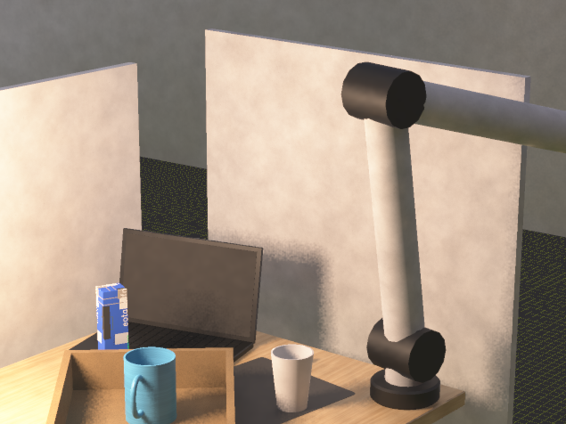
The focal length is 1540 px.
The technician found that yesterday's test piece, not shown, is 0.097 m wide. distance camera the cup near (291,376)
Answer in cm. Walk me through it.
Real size ≈ 6.2 cm
Opposite edges: (274, 378), (309, 378)
Size in pixels = 309 − 274 = 35 px
Distance from the camera = focal length × real size ÷ size in pixels = 1540 × 6.2 ÷ 35 = 272.8 cm
